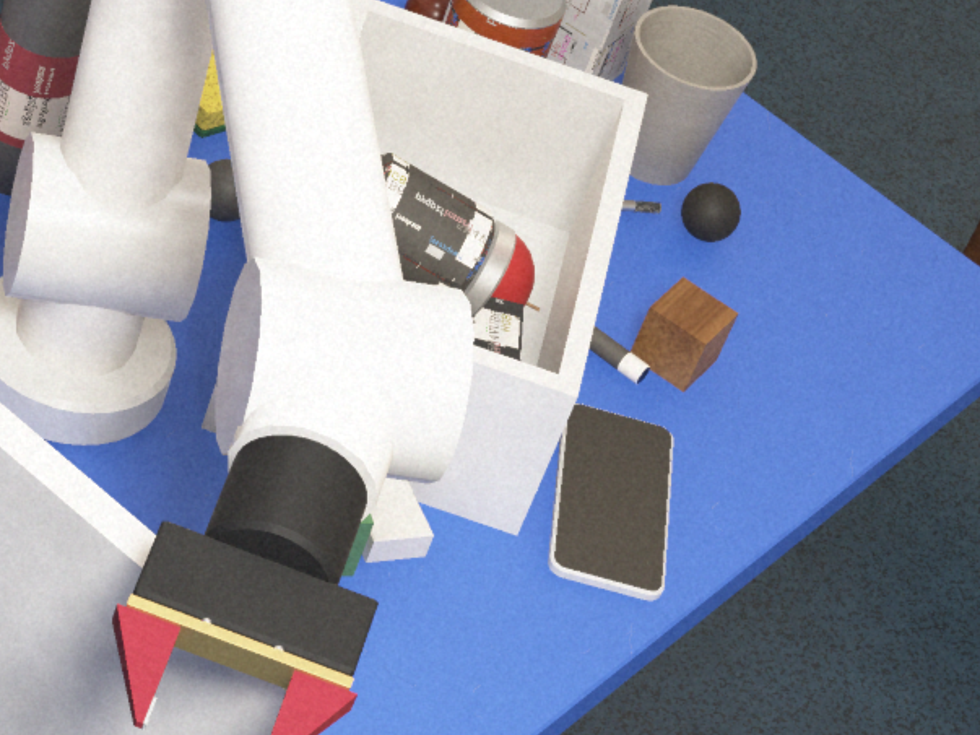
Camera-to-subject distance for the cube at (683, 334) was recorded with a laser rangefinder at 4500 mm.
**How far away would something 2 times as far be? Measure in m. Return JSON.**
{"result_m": 9}

